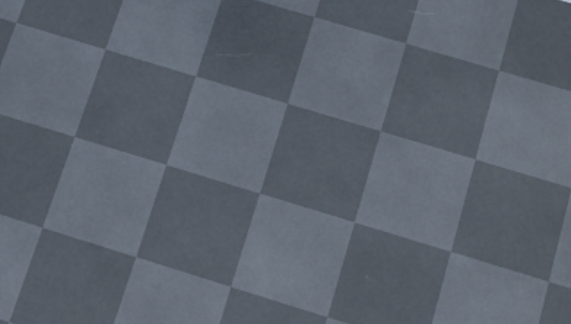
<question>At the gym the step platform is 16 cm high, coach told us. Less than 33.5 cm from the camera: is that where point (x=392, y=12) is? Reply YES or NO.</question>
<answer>NO.</answer>
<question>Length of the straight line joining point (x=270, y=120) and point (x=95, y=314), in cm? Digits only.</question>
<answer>13.2</answer>
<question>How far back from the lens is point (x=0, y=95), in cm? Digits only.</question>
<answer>38.9</answer>
